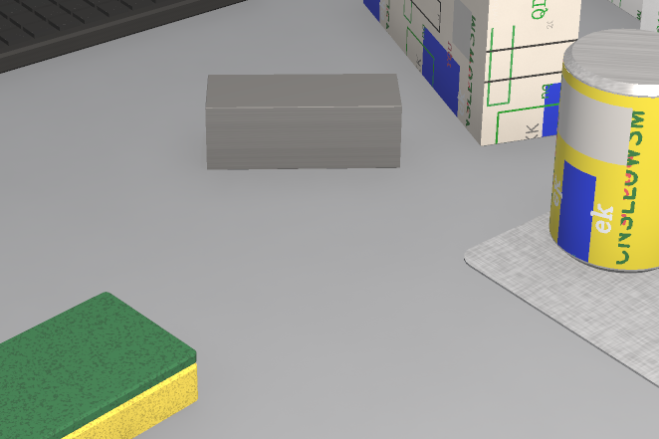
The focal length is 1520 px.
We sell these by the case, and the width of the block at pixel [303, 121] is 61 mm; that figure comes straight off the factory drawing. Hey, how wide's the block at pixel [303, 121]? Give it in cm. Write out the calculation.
Physical span = 6.1 cm, as given
So the width is 6.1 cm.
